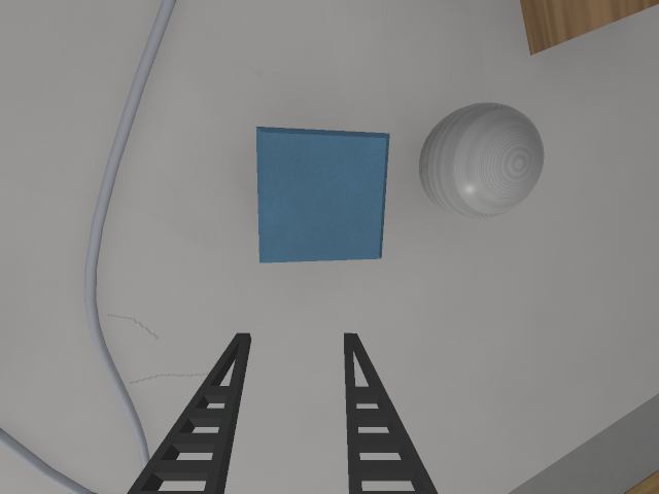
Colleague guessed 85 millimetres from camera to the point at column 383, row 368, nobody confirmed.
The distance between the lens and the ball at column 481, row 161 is 98 millimetres.
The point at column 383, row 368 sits 153 millimetres from the camera.
